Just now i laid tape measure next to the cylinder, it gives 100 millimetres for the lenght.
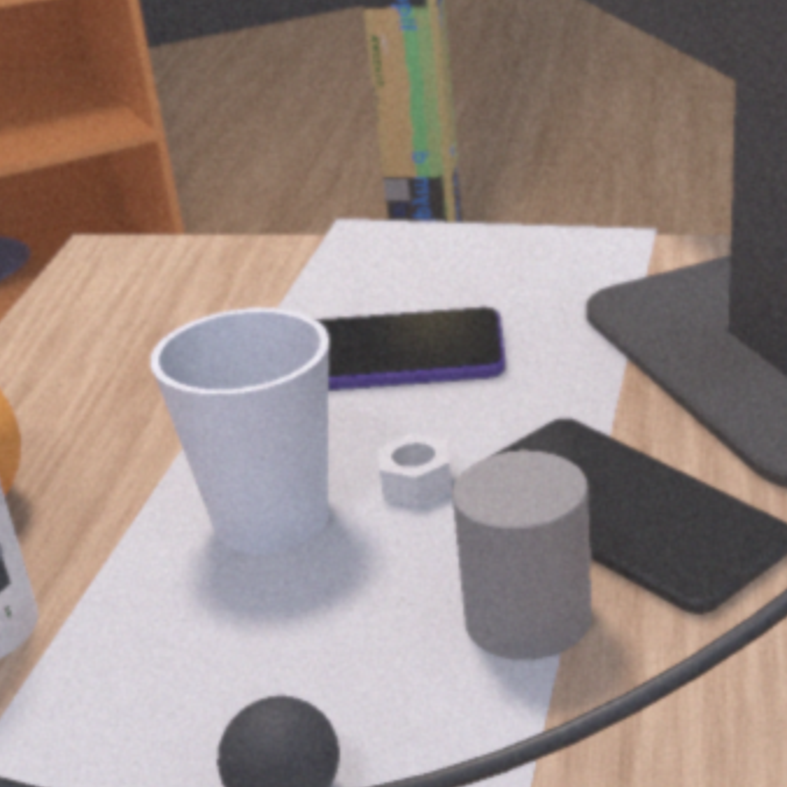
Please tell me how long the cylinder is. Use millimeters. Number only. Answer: 100
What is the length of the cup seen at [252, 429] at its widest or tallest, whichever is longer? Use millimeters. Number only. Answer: 129
